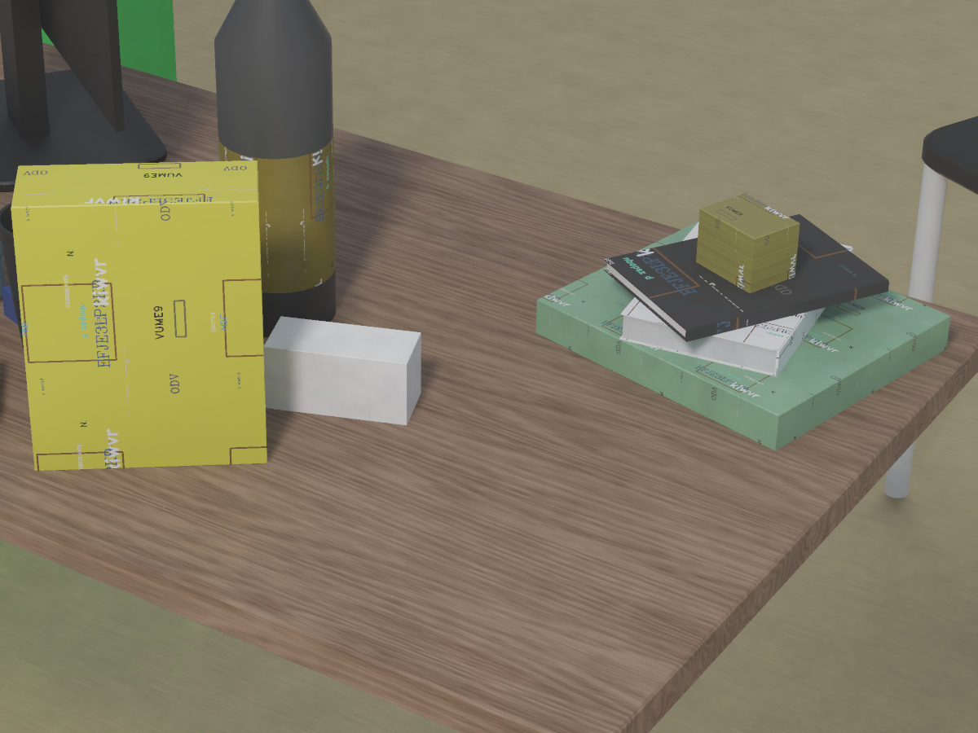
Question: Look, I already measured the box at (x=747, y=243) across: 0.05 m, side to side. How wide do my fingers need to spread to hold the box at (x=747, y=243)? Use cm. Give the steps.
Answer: Actual size ≈ 5.0 cm, as given
Answer: 5.0 cm
